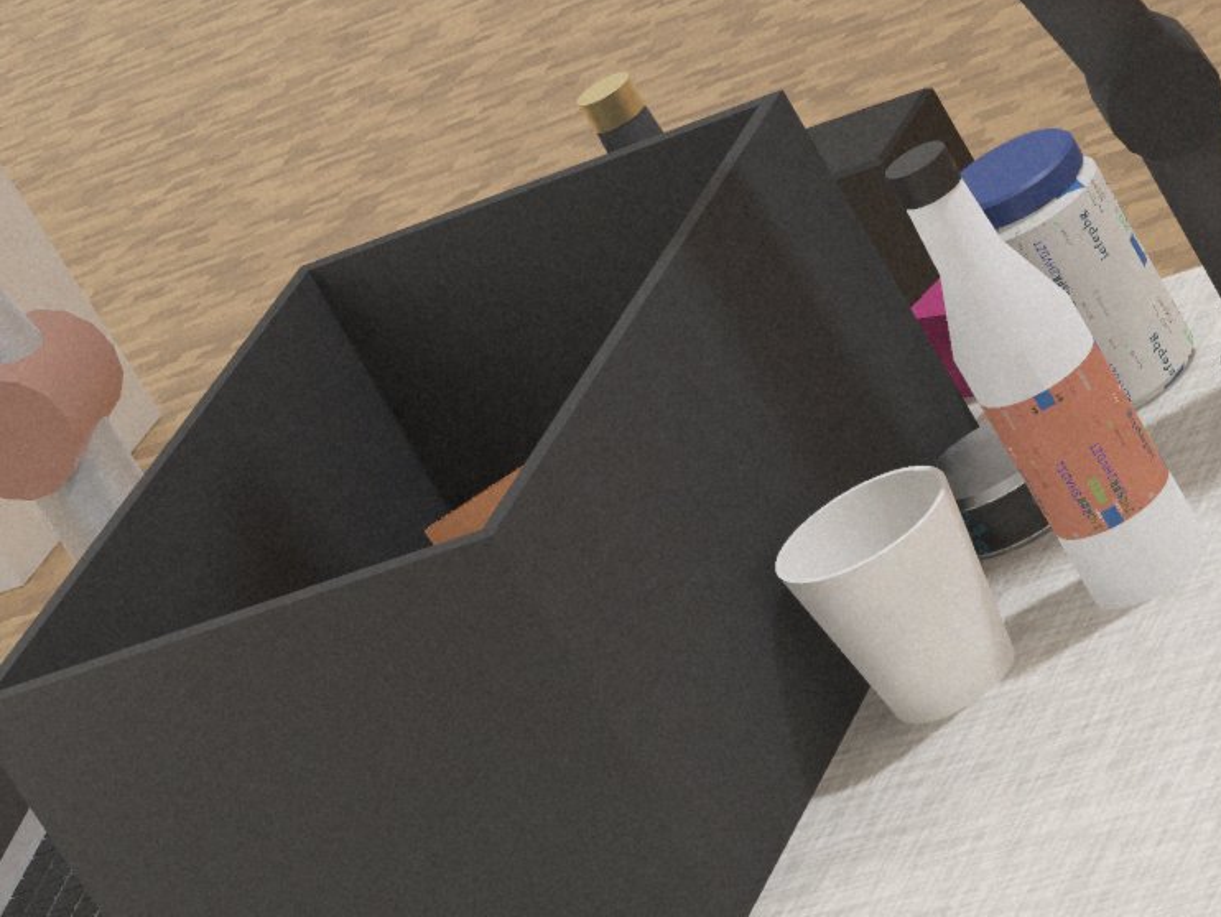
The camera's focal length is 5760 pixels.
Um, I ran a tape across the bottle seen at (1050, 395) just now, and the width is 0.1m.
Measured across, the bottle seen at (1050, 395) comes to 0.1m.
